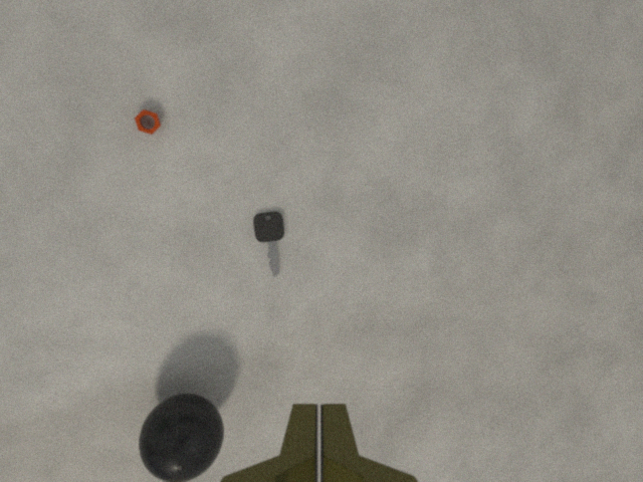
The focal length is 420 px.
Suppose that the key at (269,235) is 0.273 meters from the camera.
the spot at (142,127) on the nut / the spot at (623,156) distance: 0.349 meters
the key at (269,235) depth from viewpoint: 0.273 meters
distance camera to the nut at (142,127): 0.234 meters
